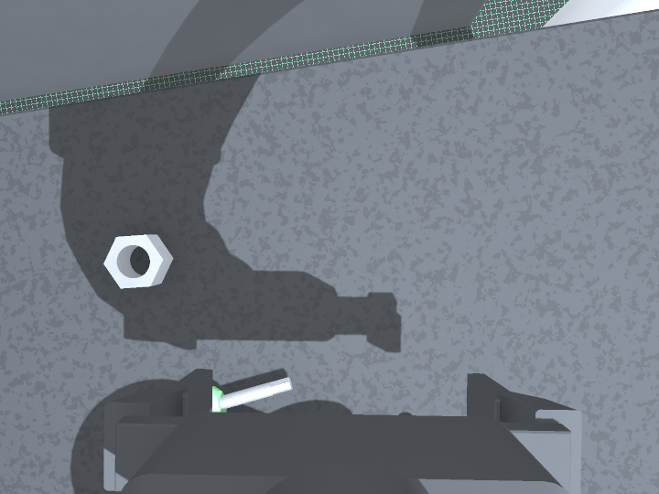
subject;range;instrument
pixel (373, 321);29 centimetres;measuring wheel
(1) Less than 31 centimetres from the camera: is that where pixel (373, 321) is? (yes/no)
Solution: Yes.
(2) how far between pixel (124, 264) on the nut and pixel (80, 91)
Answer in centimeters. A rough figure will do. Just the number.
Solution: 111
